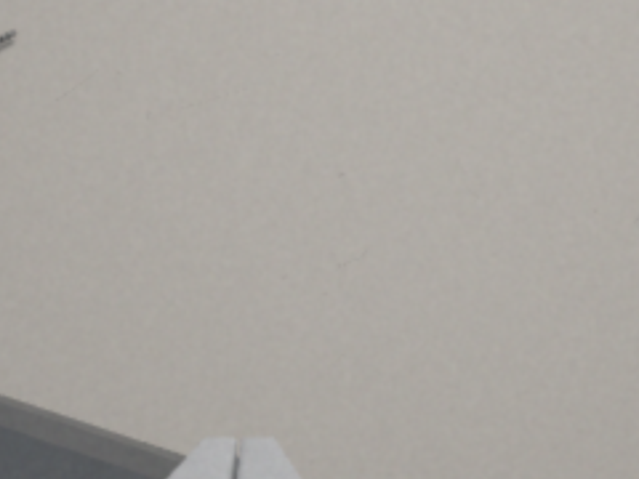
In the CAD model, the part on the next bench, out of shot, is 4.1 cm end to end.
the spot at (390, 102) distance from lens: 42.6 cm
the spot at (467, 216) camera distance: 38.6 cm
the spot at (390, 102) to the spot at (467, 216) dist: 7.1 cm
